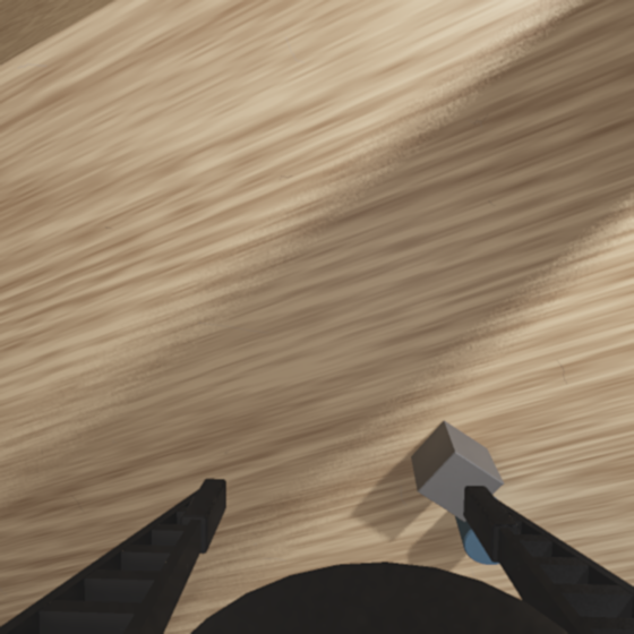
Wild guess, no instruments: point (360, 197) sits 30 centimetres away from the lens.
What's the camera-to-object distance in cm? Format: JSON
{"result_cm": 24}
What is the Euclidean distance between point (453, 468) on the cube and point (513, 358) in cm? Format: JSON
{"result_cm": 8}
